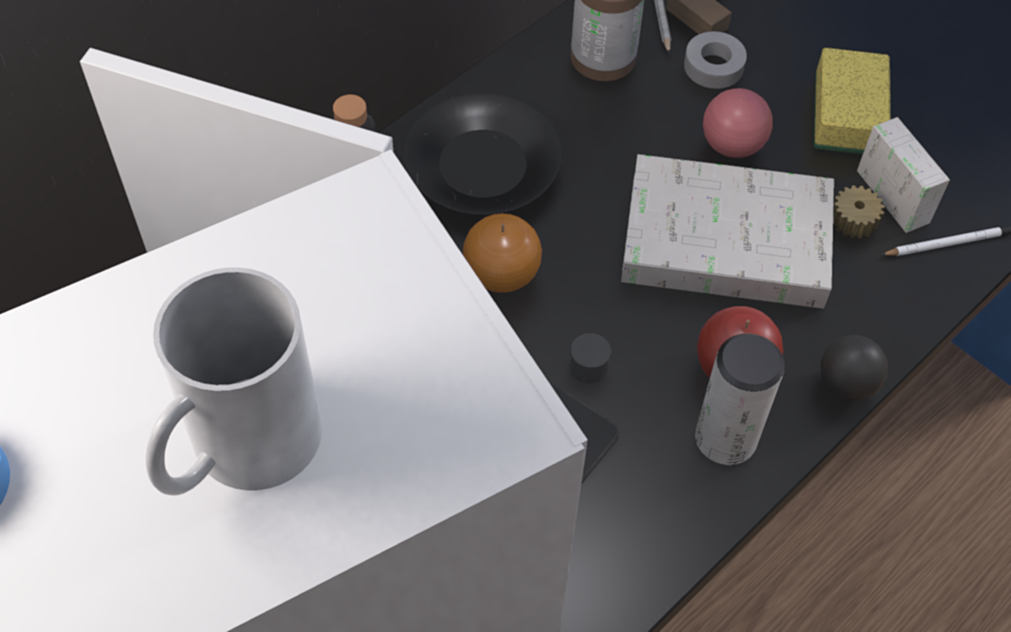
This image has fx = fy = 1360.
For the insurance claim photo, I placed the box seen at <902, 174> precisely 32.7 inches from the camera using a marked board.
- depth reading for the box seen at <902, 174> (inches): 32.7
